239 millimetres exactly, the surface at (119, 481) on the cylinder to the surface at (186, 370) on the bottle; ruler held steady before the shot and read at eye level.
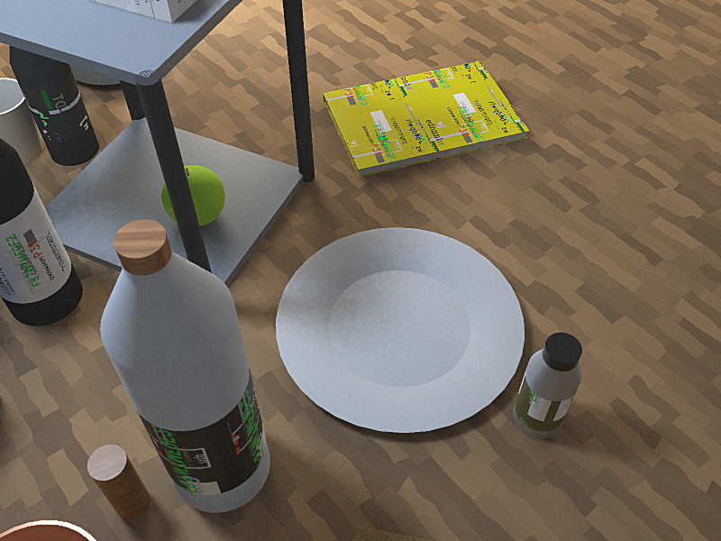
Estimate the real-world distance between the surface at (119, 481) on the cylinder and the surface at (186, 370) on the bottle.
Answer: 239 millimetres.
